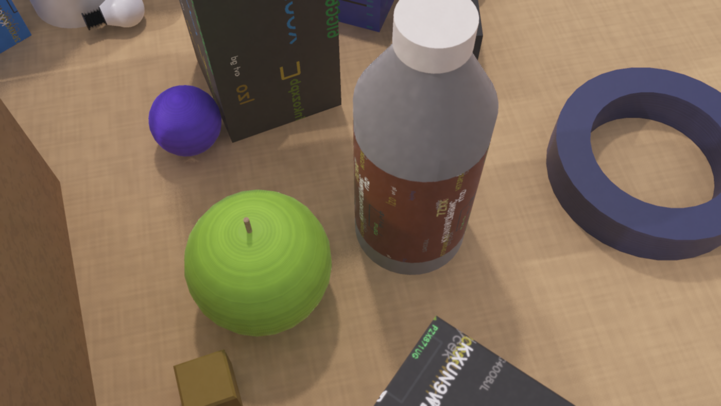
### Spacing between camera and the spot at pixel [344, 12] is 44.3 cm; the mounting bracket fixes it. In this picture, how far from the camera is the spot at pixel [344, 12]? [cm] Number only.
44.3

